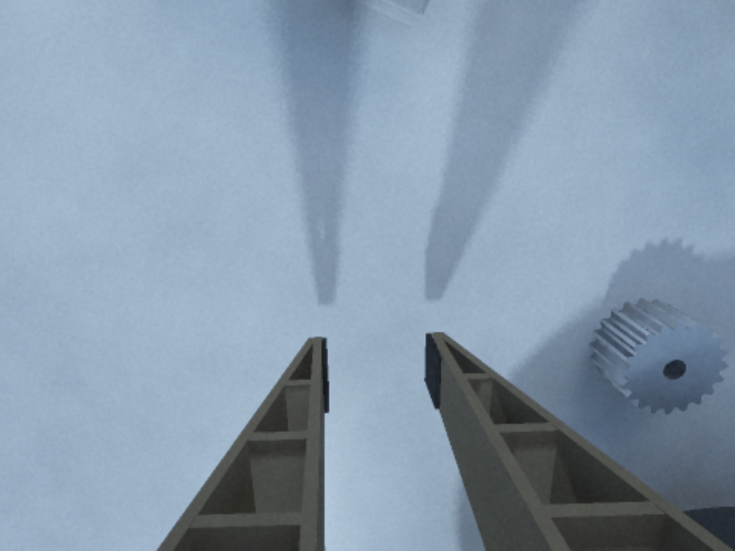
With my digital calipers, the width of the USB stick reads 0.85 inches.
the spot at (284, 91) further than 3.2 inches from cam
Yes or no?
Yes.

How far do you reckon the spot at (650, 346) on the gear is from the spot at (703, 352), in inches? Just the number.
0.6

